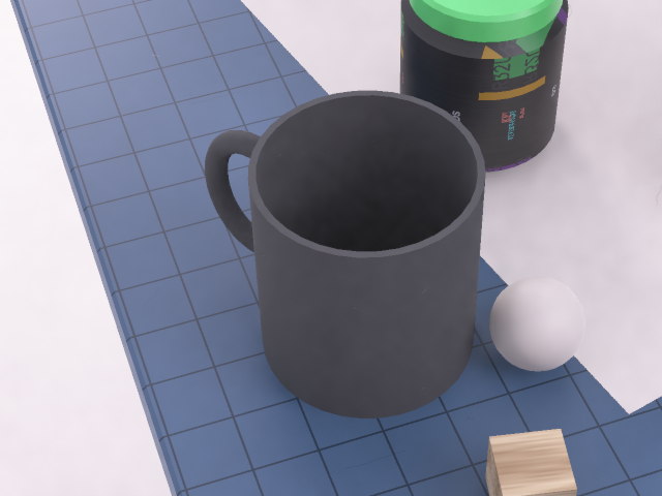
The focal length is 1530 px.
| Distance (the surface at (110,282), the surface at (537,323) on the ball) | 19.6 cm |
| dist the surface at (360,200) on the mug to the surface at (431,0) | 9.3 cm |
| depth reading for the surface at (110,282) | 69 cm |
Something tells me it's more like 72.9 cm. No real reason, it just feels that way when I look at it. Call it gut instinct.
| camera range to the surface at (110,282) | 69 cm |
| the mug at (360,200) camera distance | 66.6 cm |
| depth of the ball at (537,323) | 62.1 cm |
